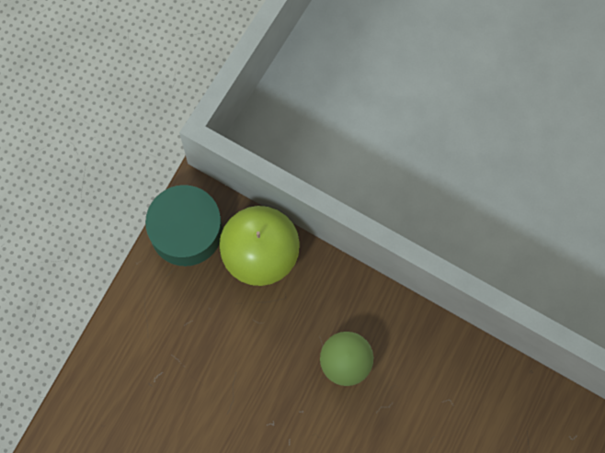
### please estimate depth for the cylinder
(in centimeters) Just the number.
91.1

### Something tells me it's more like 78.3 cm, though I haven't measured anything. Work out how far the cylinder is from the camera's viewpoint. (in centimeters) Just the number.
91.1

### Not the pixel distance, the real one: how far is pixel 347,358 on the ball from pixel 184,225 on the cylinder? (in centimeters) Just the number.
16.1

